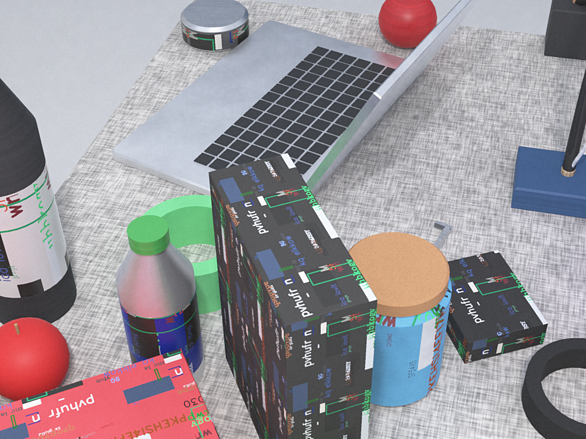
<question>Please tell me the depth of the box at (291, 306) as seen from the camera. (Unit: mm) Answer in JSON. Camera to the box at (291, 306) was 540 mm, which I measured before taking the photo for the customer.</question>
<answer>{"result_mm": 540}</answer>
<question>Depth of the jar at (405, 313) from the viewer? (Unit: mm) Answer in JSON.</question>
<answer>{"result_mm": 656}</answer>
